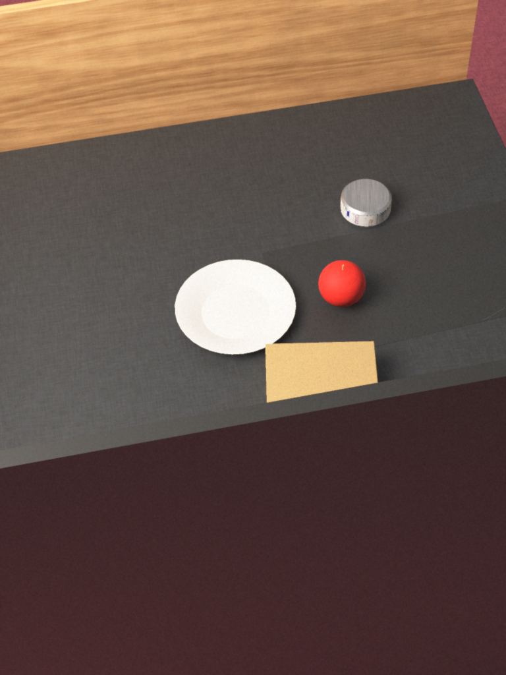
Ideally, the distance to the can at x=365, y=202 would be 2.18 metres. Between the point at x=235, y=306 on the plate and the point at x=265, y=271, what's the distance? 0.08 metres
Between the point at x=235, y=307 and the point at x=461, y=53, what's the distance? 0.73 metres
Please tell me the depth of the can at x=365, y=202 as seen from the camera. 1.98 metres
